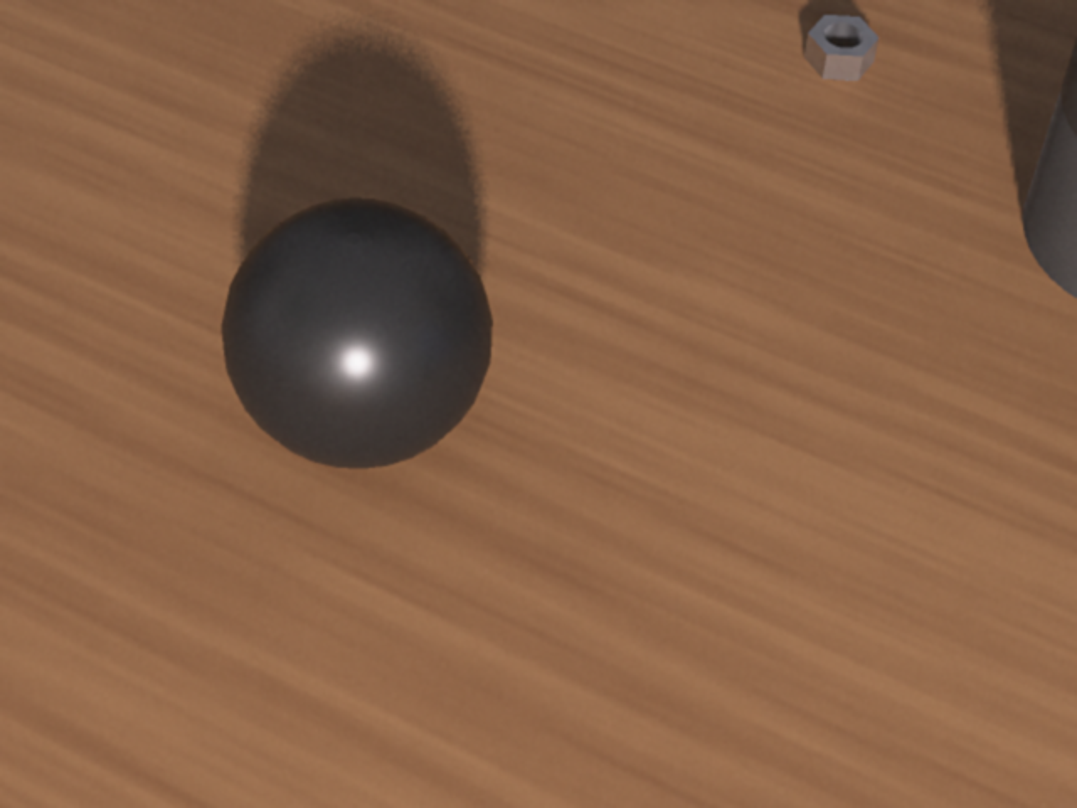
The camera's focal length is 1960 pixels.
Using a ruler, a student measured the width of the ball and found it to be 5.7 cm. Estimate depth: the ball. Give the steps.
Physical size = 5.7 cm (your figure)
Opposite edges: (261, 238), (452, 428)
Size in pixels = √((452 − 261)² + (428 − 238)²) = 269 px
Distance = focal length × physical size ÷ size in pixels = 1960 × 5.7 ÷ 269 = 41.5 cm
